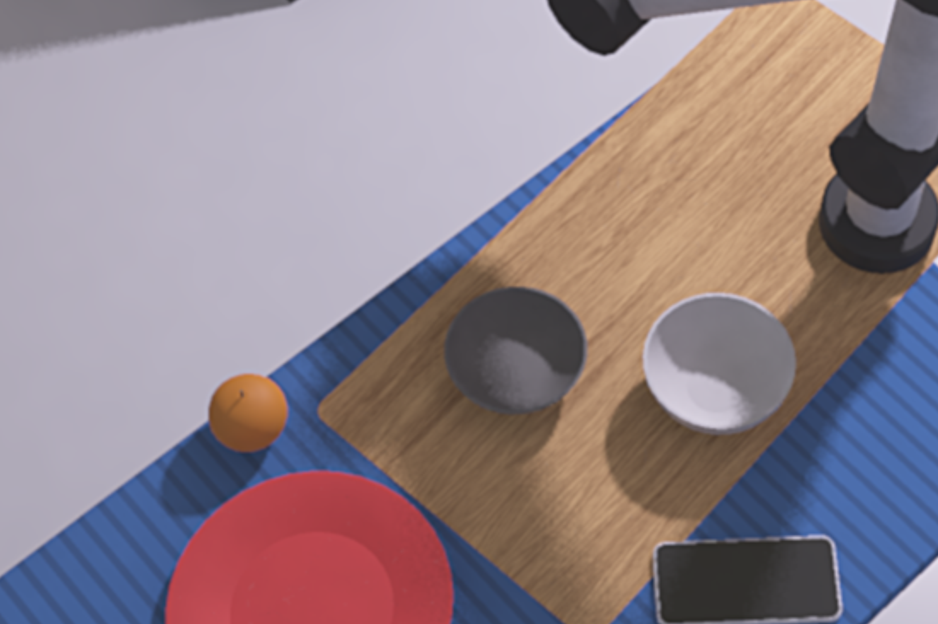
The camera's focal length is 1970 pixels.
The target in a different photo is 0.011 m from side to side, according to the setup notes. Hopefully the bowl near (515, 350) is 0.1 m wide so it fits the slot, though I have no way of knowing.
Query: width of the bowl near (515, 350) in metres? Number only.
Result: 0.13
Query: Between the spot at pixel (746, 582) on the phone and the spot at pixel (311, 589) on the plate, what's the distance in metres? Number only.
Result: 0.38
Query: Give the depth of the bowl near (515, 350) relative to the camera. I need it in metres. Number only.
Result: 1.85
